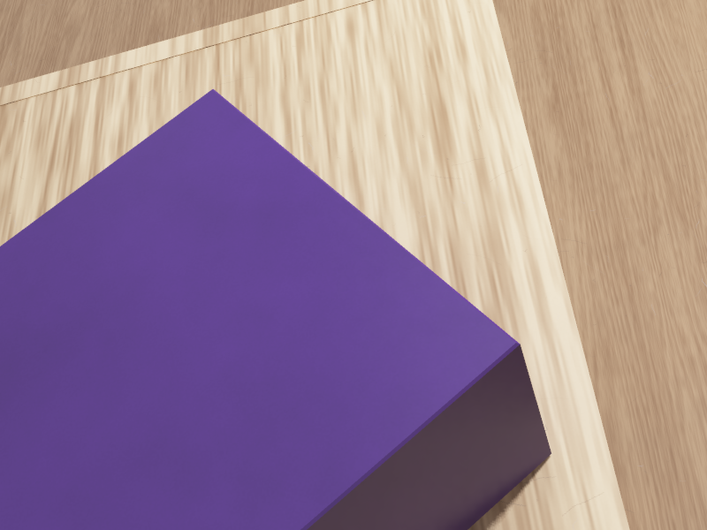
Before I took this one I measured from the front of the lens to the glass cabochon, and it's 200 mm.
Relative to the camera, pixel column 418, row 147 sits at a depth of 451 mm.
